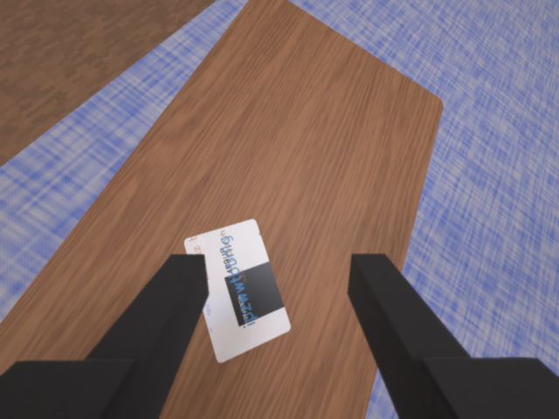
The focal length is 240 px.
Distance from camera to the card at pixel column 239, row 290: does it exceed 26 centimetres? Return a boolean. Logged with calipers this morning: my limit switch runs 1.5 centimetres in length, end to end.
False
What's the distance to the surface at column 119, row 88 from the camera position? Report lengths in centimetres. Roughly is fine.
19 centimetres
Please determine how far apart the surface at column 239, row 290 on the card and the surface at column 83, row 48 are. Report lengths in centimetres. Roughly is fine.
135 centimetres
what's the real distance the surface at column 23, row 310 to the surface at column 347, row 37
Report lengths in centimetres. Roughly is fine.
36 centimetres
